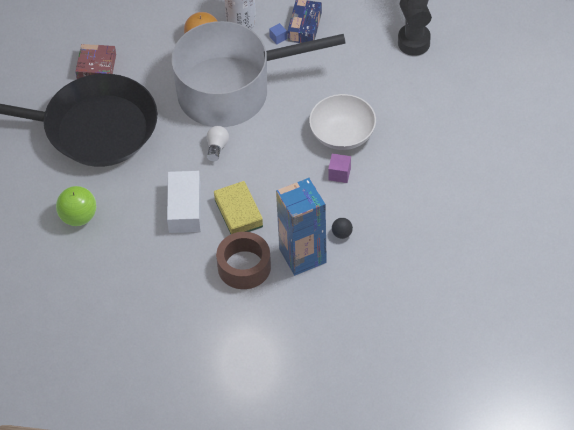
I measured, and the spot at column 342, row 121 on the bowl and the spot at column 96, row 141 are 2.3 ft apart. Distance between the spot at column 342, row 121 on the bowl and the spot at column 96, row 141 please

2.3 ft

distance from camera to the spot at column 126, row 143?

~17 ft

